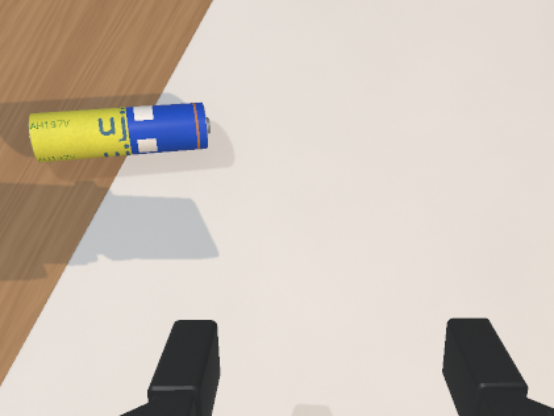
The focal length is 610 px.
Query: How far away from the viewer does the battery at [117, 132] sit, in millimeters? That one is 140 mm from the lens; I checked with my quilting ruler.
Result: 140
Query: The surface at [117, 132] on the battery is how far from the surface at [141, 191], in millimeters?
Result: 16
